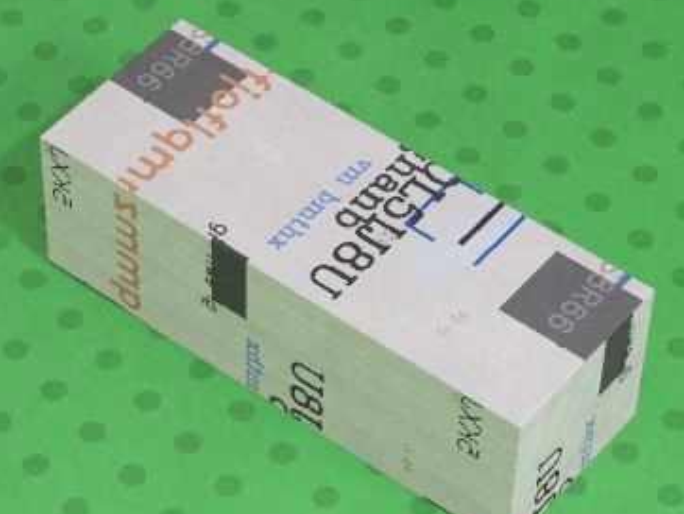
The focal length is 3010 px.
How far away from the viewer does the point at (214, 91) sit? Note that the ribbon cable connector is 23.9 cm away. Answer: approximately 109 cm
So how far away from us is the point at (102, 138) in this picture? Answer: approximately 107.3 cm
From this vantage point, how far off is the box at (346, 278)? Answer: approximately 103.1 cm
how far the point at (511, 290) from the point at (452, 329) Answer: approximately 2.7 cm
